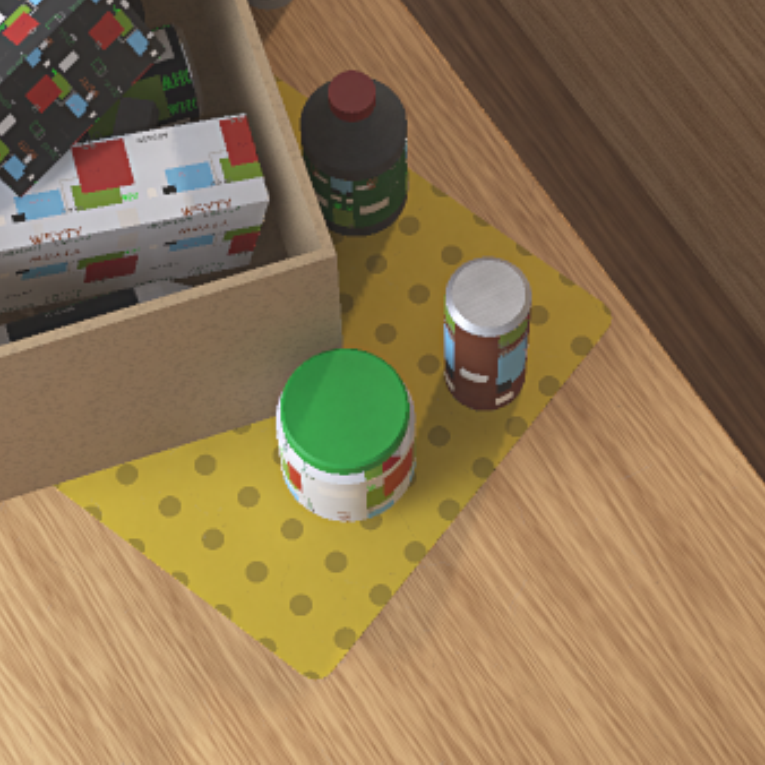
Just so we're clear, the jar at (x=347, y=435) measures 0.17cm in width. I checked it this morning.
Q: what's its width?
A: It looks closer to 8cm, so I'd double-check that 0.17cm.
